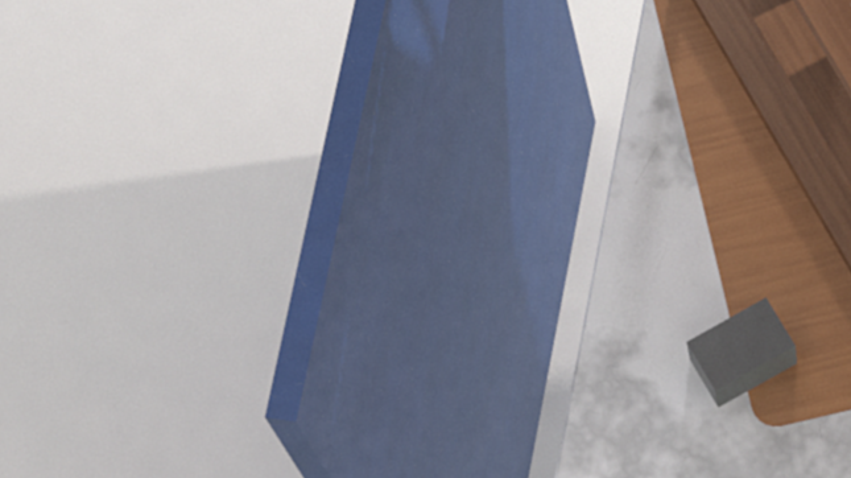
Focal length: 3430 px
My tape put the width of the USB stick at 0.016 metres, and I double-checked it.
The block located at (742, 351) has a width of 0.06 metres.
